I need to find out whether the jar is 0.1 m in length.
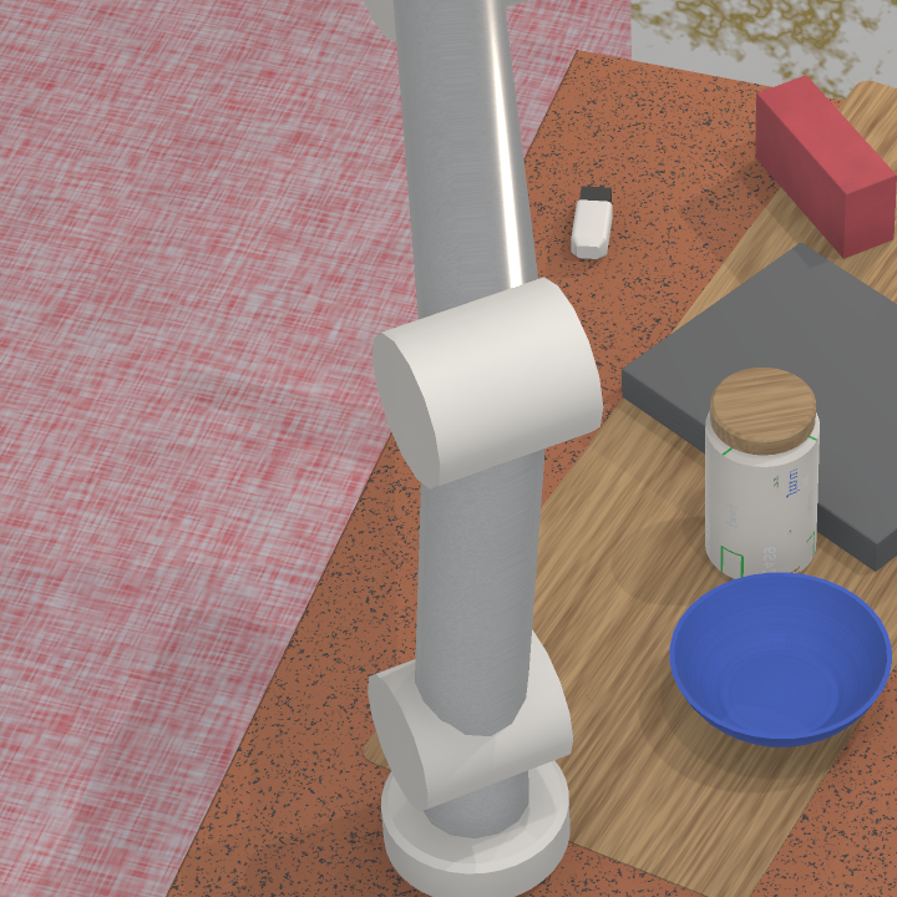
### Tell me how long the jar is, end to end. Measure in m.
0.13 m

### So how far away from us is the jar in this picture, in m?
2.34 m

